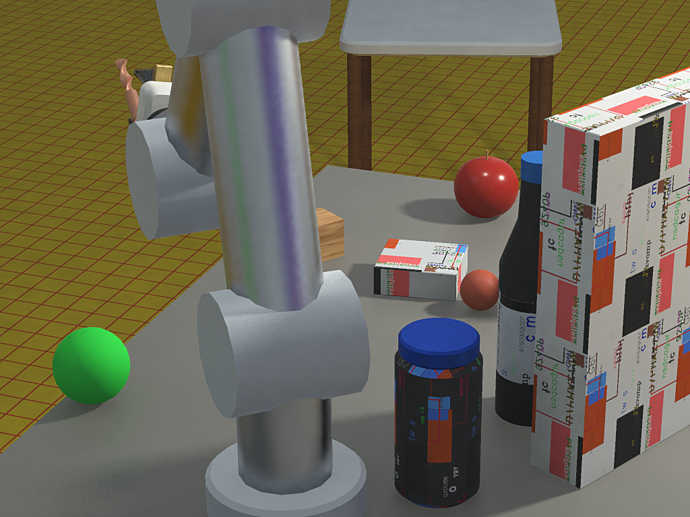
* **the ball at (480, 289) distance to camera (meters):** 1.58
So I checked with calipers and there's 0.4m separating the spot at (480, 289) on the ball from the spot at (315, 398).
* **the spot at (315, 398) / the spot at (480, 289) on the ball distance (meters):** 0.4
